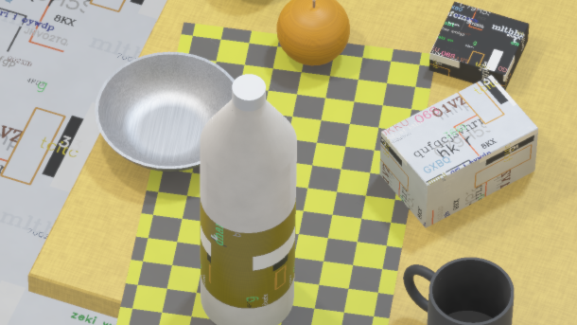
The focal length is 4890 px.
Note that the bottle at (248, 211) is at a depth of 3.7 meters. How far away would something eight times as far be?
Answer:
29.6 meters
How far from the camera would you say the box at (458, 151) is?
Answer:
Approx. 3.87 meters
